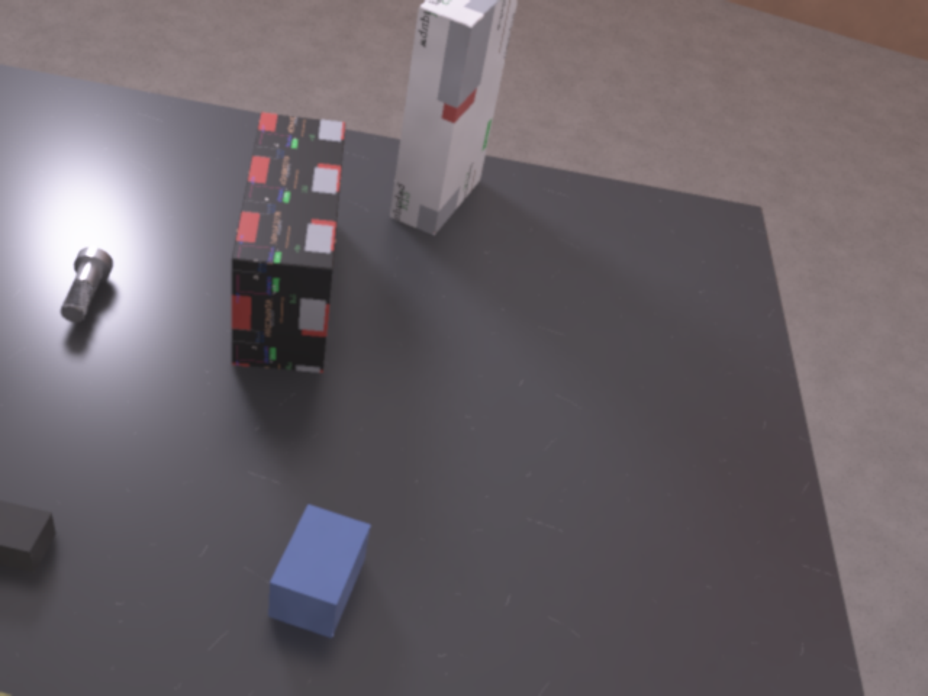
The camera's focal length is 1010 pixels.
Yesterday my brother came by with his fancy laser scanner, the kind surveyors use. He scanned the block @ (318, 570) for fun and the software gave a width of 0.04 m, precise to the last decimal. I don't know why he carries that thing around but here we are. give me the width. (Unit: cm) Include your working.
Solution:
Real size = 4.0 cm (as stated)
So the width is 4.0 cm.
